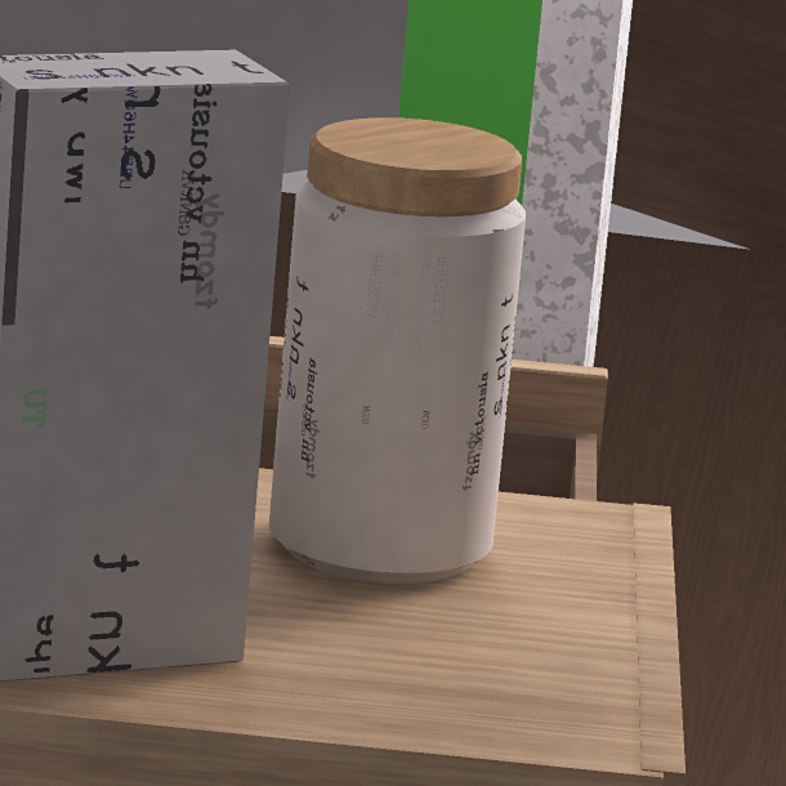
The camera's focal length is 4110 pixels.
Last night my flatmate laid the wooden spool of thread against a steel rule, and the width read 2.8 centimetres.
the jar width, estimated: 7.2 centimetres
